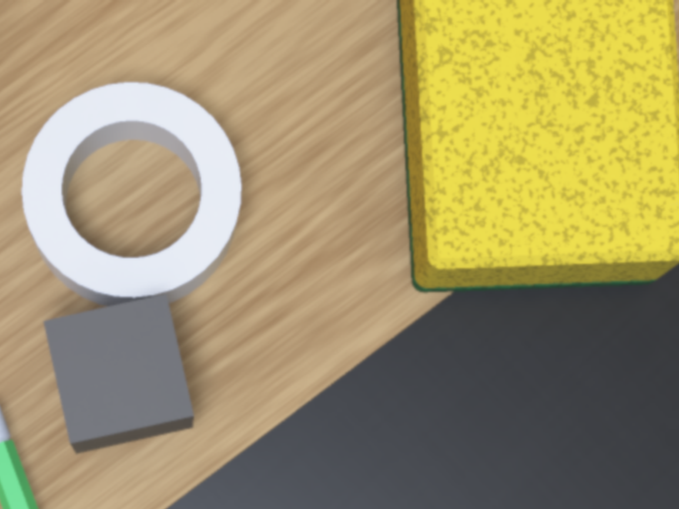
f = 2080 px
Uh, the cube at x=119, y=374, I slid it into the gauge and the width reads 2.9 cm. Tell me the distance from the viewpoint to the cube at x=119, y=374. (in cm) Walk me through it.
Physical span = 2.9 cm, as given
Endpoints: (59, 387), (180, 360)
Span in the image = √((180 − 59)² + (387 − 360)²) = 124 px
Distance = focal length × physical span ÷ span in the image = 2080 × 2.9 ÷ 124 = 48.6 cm
